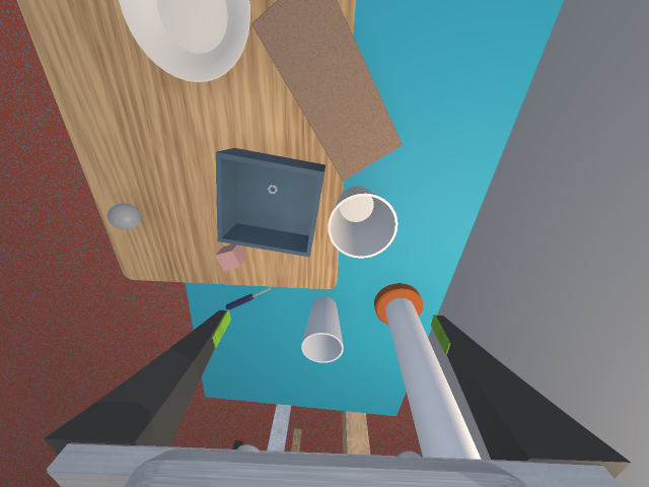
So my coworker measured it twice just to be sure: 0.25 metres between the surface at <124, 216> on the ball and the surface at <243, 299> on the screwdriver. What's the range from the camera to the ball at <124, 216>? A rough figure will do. 0.4 metres
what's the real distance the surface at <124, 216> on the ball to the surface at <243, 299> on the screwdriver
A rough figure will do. 0.25 metres
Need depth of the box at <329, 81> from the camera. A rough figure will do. 0.27 metres
